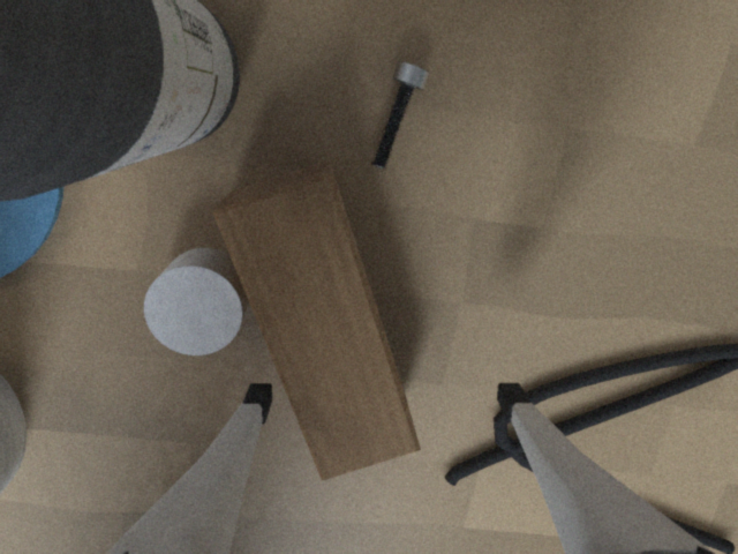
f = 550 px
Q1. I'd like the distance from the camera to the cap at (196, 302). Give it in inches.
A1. 7.1 inches

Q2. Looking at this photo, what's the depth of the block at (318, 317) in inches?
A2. 6.7 inches

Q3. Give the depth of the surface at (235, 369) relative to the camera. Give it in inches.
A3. 8.5 inches

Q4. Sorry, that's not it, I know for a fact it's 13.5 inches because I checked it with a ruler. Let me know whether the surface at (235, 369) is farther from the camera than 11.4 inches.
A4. yes

